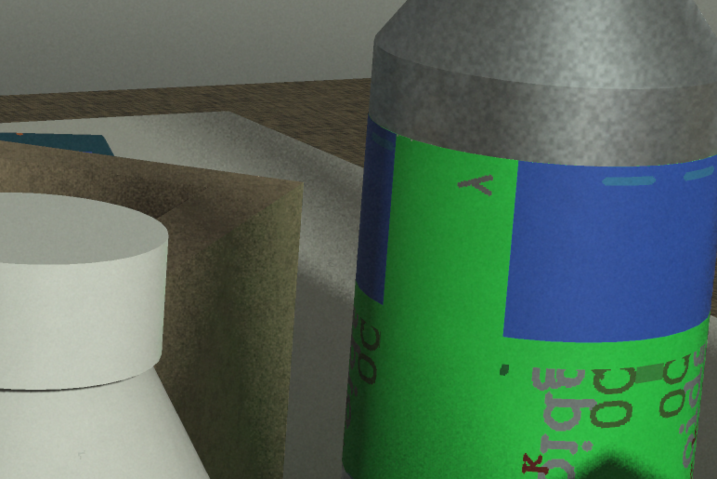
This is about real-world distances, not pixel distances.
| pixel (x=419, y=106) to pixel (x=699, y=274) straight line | 2.5in |
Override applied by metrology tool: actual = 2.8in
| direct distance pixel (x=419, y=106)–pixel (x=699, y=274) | 2.8in |
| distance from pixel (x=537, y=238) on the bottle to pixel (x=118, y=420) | 9.7in |
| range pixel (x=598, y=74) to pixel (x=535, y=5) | 0.8in |
